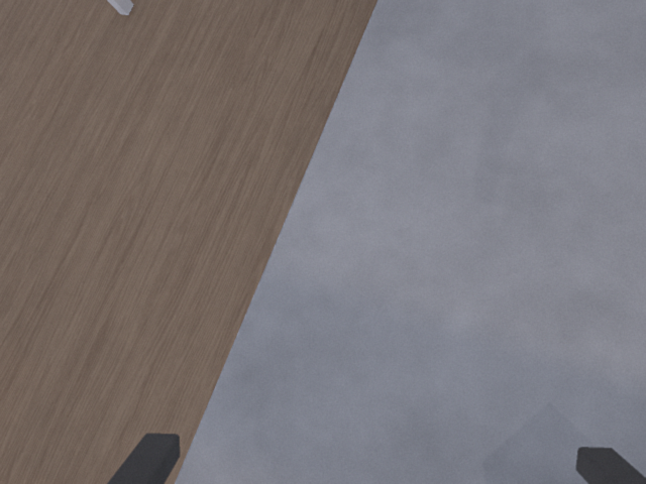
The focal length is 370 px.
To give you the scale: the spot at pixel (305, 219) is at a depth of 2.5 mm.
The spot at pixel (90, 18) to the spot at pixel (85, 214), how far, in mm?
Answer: 871 mm
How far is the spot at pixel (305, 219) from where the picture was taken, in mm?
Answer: It looks closer to 242 mm, so I'd double-check that 2.5 mm.
